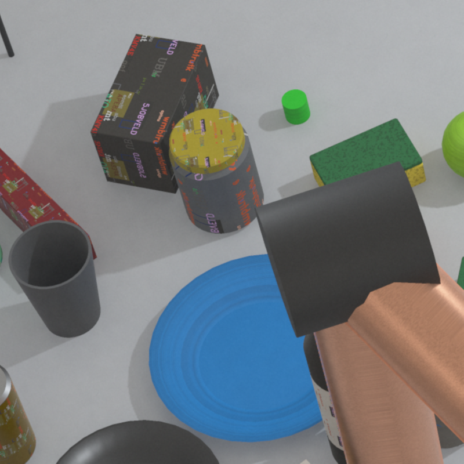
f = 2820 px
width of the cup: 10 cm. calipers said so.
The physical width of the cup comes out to 10 cm.
